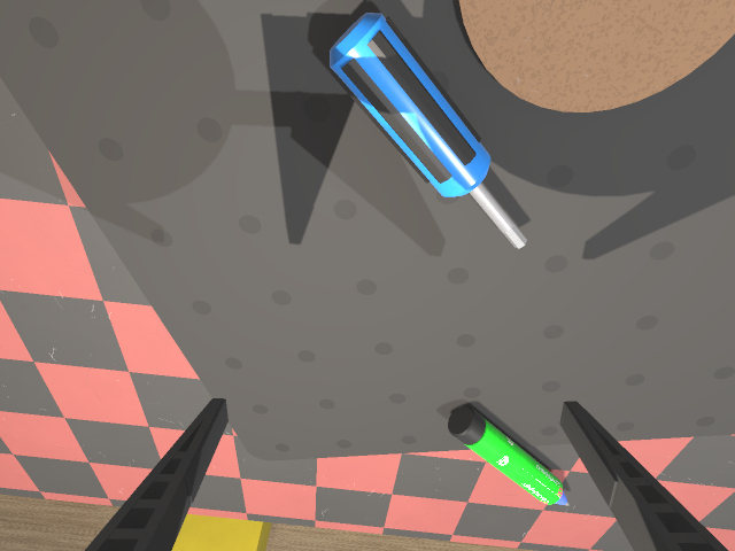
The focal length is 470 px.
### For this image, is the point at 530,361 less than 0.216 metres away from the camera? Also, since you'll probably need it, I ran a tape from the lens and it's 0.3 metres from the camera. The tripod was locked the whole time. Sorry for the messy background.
no

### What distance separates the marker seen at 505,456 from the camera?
0.332 metres

